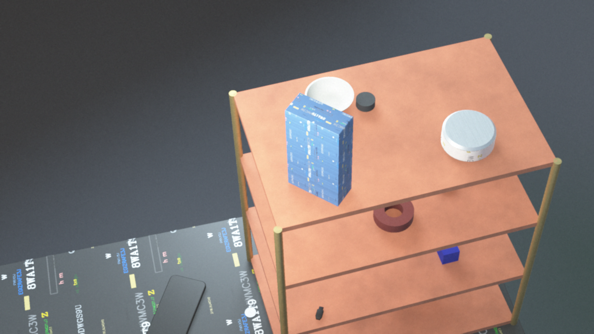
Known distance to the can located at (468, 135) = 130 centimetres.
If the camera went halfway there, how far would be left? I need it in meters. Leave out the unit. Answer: 0.65
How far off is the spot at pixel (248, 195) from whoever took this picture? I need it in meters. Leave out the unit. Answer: 2.56
